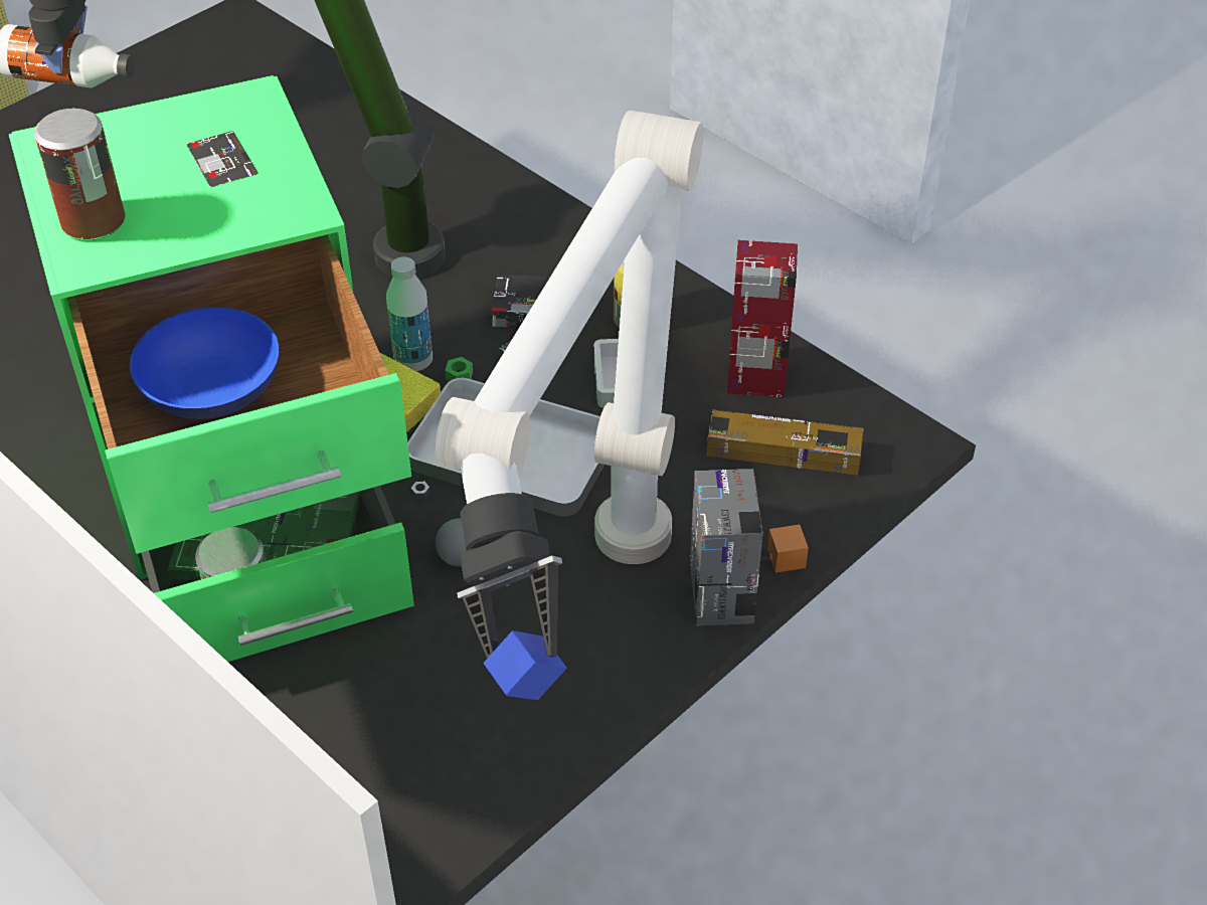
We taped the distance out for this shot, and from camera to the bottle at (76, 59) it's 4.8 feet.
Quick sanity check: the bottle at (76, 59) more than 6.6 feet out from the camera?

No

